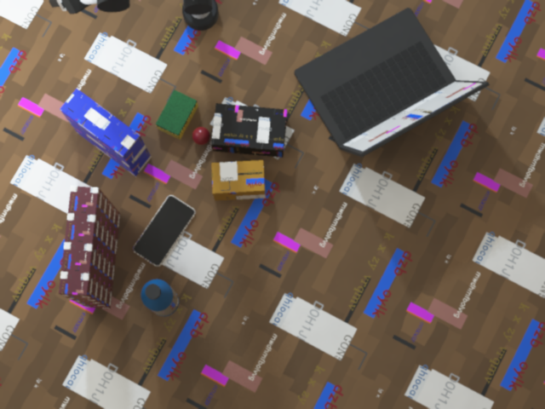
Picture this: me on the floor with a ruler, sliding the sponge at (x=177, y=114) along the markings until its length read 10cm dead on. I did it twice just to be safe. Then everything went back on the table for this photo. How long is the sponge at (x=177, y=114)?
10cm

